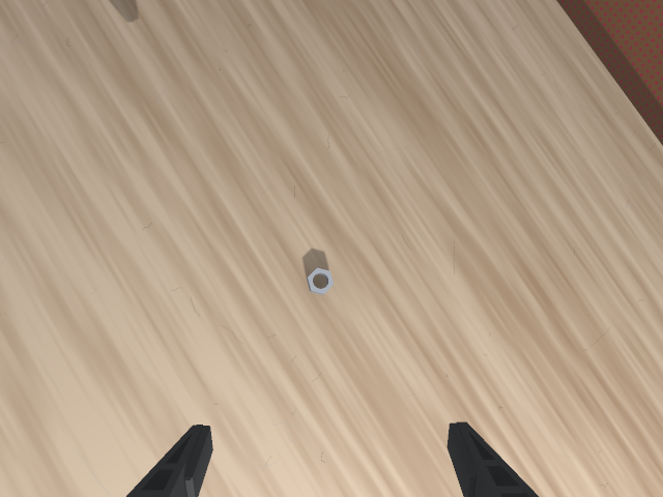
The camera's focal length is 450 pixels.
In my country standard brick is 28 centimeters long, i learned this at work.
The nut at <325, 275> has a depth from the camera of 24.4 centimeters.
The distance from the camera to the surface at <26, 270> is 22.7 centimeters.
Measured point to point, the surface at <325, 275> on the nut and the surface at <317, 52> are 13.9 centimeters apart.
